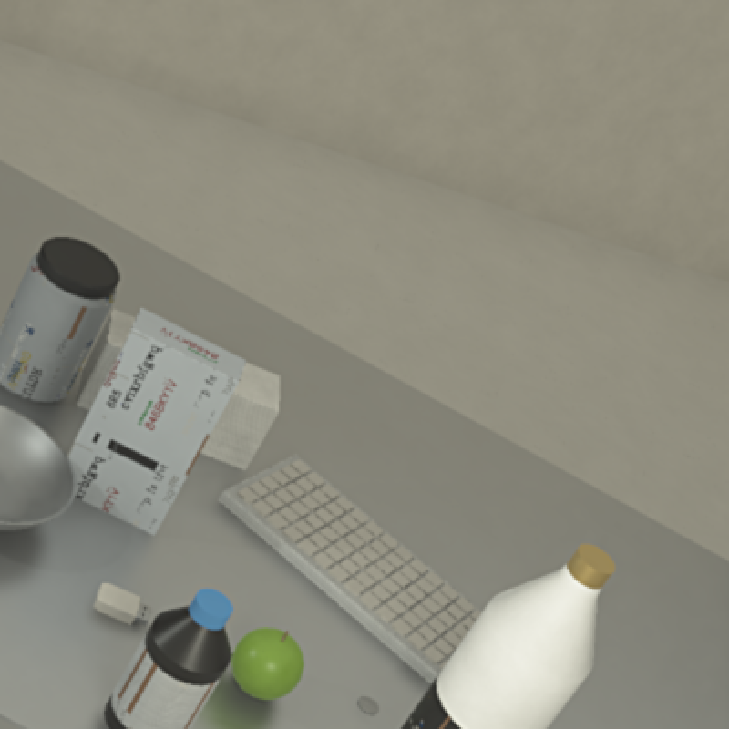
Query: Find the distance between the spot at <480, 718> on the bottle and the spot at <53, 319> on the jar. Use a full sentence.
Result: A string stretched from the spot at <480, 718> on the bottle to the spot at <53, 319> on the jar would measure 1.8 ft.
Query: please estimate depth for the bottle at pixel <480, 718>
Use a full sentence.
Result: The camera is separated from the bottle at pixel <480, 718> by 4.3 ft.
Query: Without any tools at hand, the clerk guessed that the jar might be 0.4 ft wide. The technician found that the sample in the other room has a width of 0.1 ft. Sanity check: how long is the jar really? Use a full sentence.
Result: The true length of the jar, not its pixel size, is 0.5 ft.
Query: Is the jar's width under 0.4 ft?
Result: yes
